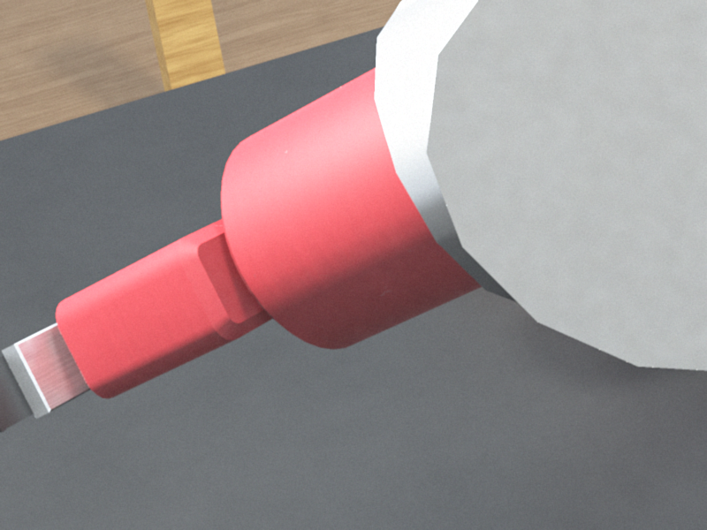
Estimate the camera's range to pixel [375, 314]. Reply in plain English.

Roughly 52.8cm.

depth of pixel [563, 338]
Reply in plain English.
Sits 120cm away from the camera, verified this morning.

The depth is 120cm.

